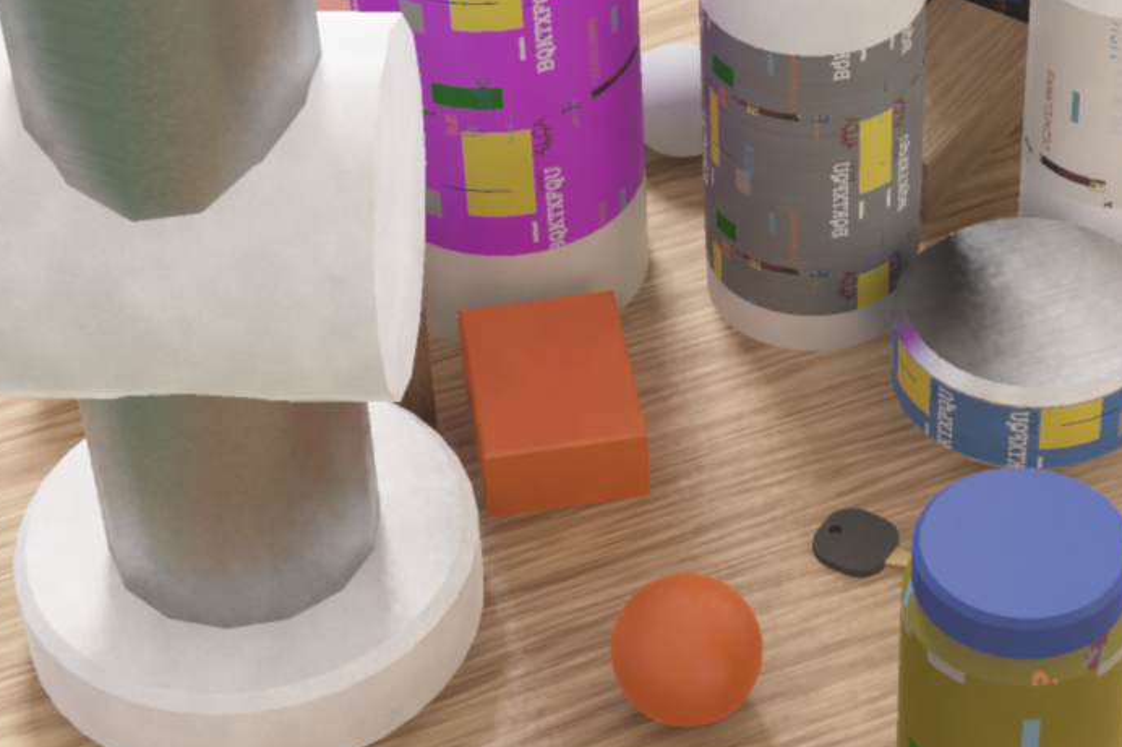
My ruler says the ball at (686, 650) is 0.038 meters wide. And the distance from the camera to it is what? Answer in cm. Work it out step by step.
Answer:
Real size = 3.8 cm (from the question)
Edges: (612, 648), (762, 648)
Apparent size = 762 - 612 = 150 px
Focal length ≈ 3290 px
Depth = focal length · real size / apparent size = 3290 · 3.8 / 150 = 83.3 cm
